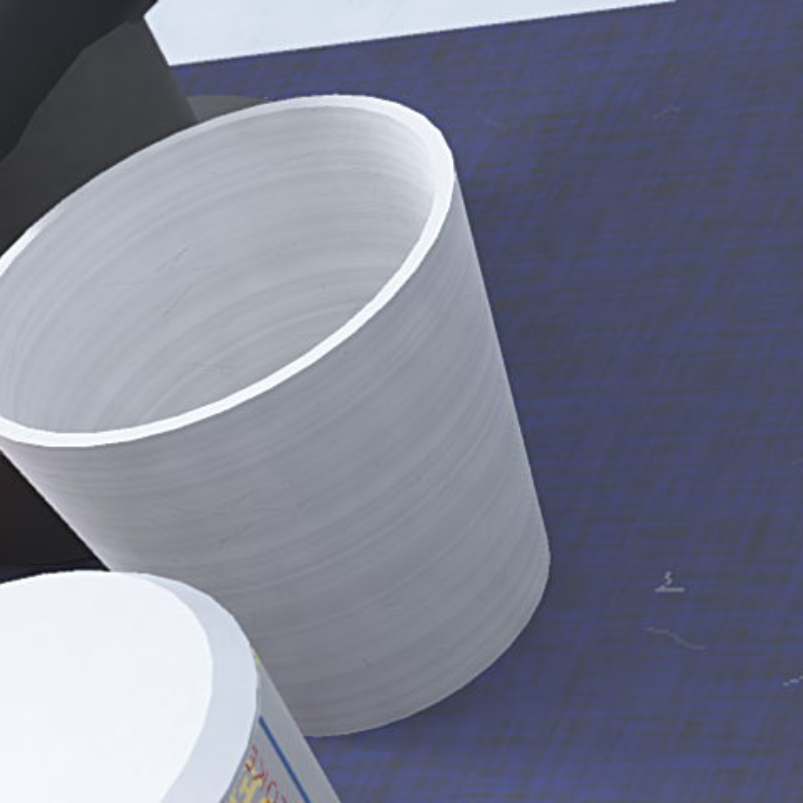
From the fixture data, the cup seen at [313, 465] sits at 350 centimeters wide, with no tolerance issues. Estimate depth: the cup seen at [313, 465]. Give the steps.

350 centimeters can't be right, so I'll go by the picture.
Real span: about 7.9 cm
Endpoints: (36, 486), (503, 369)
Span in the image = sqrt((503 - 36)^2 + (486 - 369)^2) = 481 px
Focal length: about 3370 px
Depth = focal length * real span / span in the image = 3370 * 7.9 / 481 = 55.3 cm
